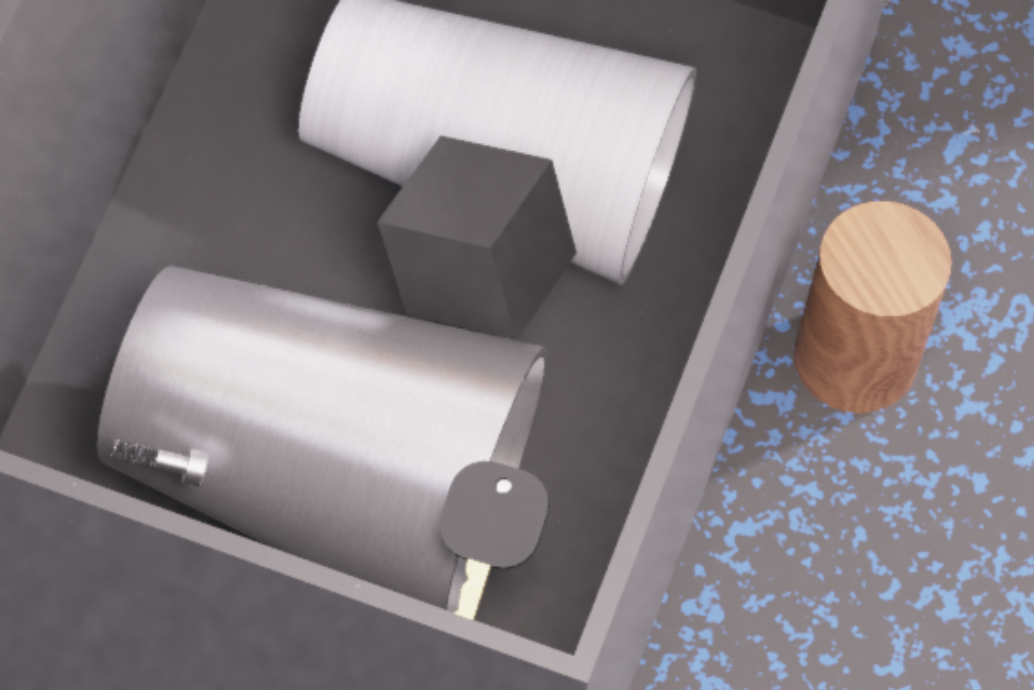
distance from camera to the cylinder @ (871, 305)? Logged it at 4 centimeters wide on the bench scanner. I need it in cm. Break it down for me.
True size ≈ 4.0 cm (as stated)
Edges: (810, 289), (930, 324)
Apparent size = √((930 - 810)² + (324 - 289)²) = 125 px
Focal length ≈ 3620 px
Depth = focal length · true size / apparent size = 3620 · 4.0 / 125 = 115.8 cm
